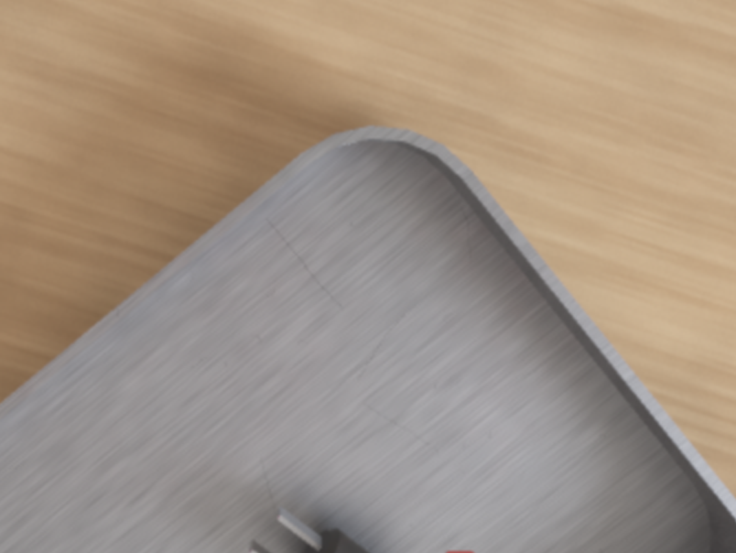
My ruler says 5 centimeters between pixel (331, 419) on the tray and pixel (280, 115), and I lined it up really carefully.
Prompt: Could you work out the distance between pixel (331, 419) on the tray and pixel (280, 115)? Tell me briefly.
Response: You said it's 5 centimeters.

